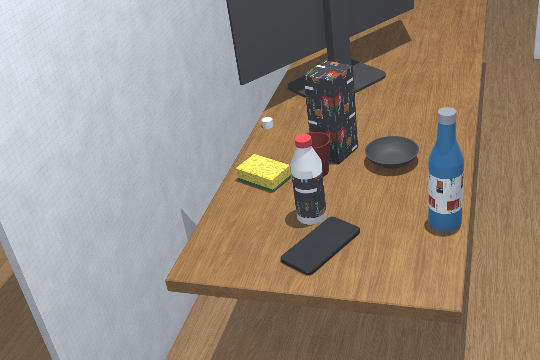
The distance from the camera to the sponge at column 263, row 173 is 142.5 centimeters.
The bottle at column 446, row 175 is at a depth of 118.2 centimeters.
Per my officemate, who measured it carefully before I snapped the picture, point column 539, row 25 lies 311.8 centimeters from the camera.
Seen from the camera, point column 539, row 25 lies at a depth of 311.8 centimeters.
